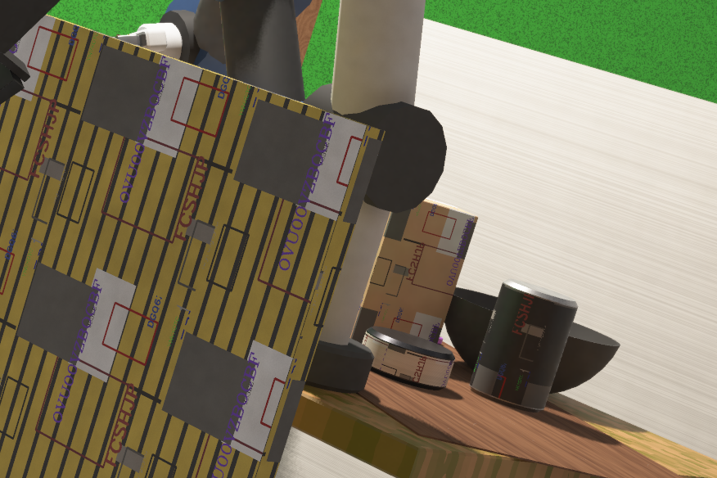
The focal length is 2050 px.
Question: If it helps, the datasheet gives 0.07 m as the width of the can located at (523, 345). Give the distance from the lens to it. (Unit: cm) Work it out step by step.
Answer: Physical size = 7.0 cm (from the question)
Edge pixels: (486, 333), (560, 358)
Size in pixels = √((560 - 486)² + (358 - 333)²) = 78 px
Depth = focal length × physical size / size in pixels = 2050 × 7.0 / 78 = 184.0 cm
